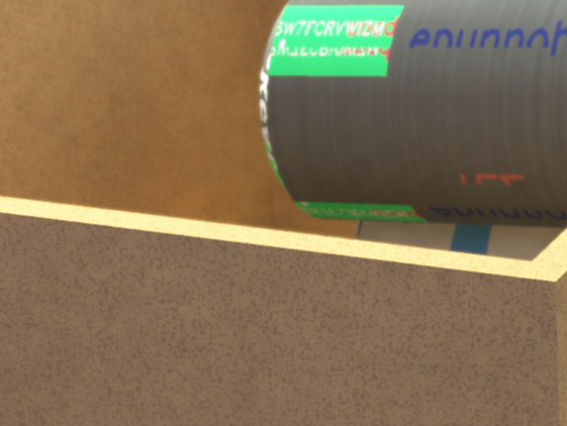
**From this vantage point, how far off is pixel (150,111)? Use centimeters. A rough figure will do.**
It's roughly 94 cm from the lens.

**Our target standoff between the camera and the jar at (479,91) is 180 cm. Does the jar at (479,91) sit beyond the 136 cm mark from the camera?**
no

